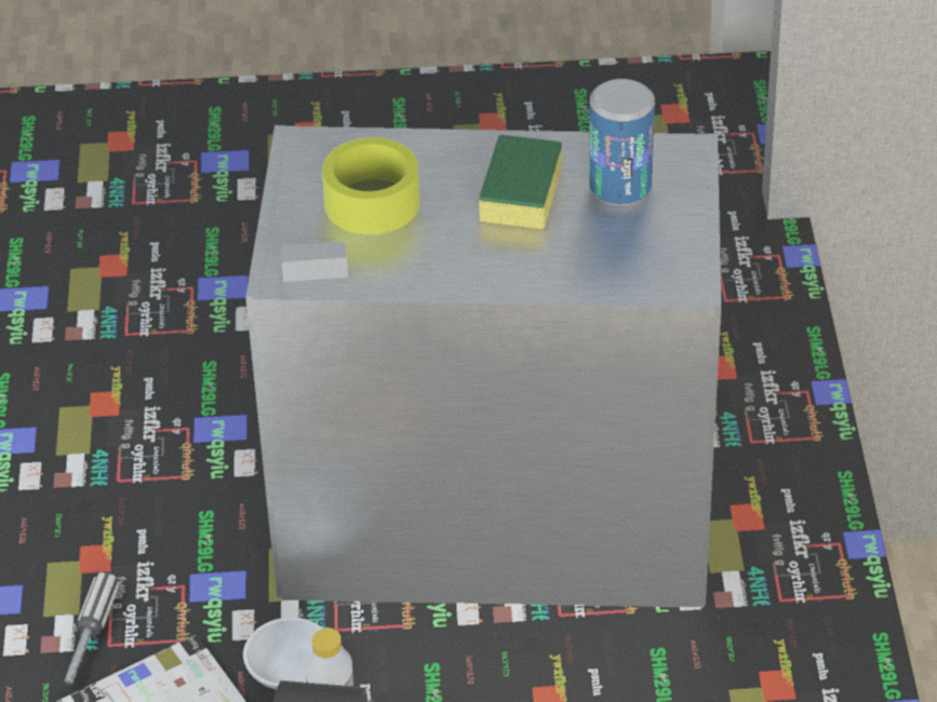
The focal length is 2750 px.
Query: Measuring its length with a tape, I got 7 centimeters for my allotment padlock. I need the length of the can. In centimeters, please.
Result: It's about 13 cm long.
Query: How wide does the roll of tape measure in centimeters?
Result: About 10 cm.
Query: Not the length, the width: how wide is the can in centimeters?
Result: I'd say 7 cm.
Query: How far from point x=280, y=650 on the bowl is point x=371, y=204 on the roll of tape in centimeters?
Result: Approximately 53 cm.
